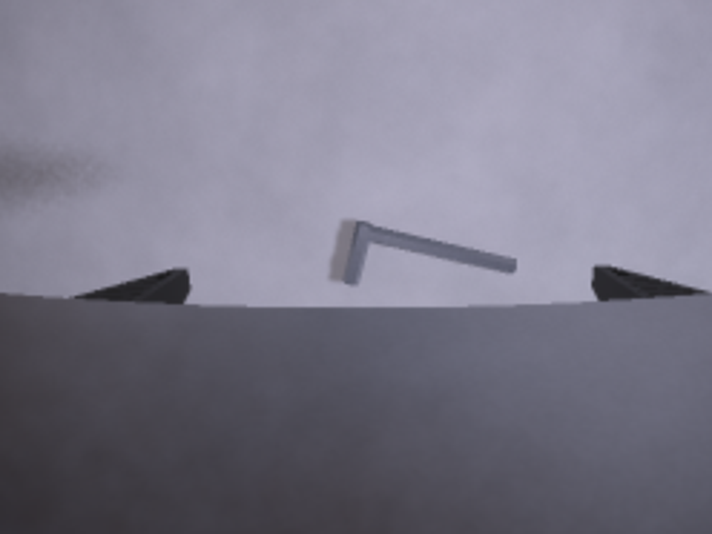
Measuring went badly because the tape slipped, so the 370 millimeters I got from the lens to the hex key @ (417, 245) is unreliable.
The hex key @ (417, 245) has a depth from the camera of 280 millimeters.
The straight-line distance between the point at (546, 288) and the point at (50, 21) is 294 millimeters.
